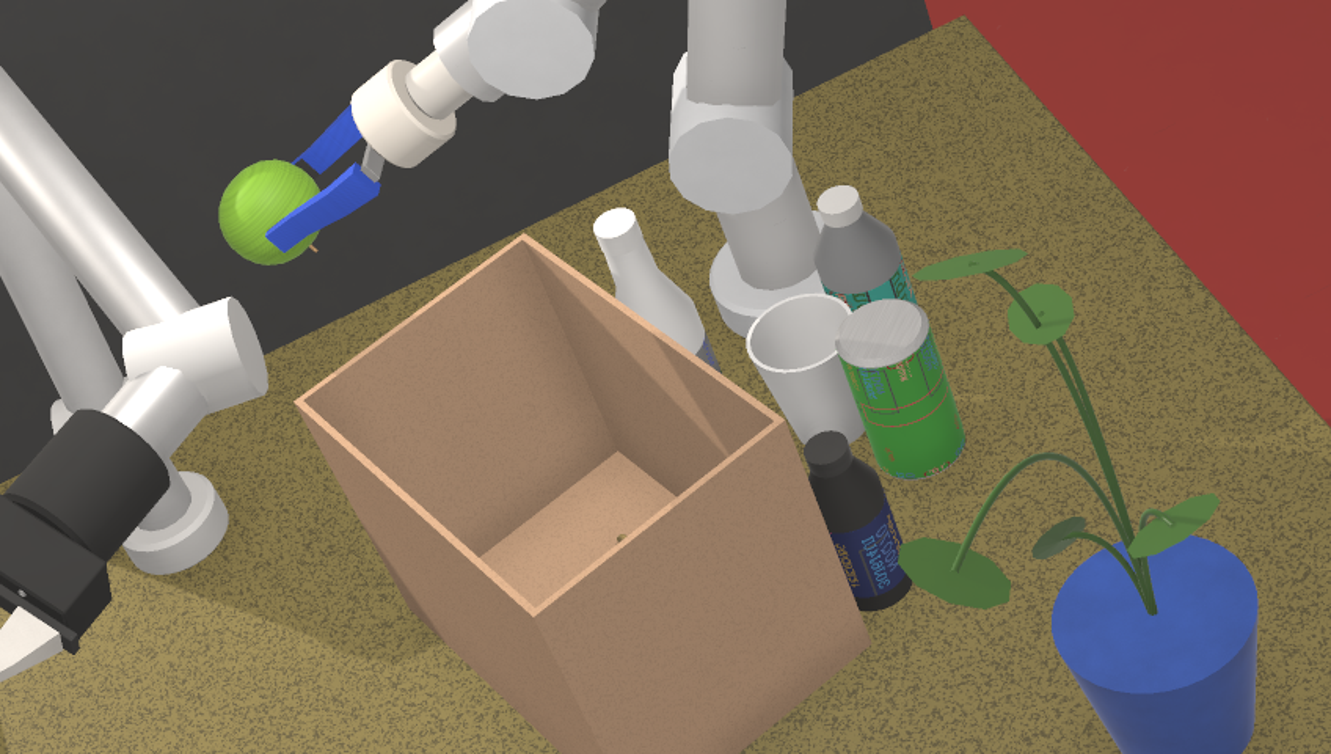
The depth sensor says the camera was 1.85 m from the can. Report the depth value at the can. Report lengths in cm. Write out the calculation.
Distance = 185.0 cm (given)
Answer: 185.0 cm
